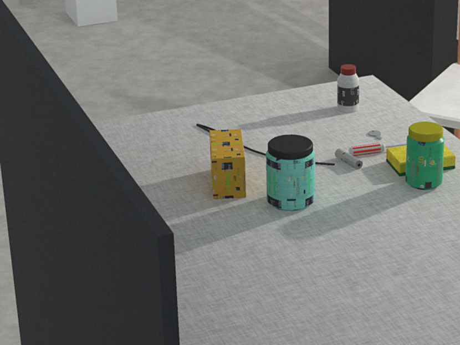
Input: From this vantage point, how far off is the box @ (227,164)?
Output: approx. 2.28 m
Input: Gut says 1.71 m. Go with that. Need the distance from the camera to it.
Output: approx. 2.28 m
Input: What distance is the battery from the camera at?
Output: approx. 2.42 m
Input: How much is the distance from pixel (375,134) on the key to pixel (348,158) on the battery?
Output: approx. 0.15 m
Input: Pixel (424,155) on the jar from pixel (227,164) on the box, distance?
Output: approx. 0.35 m
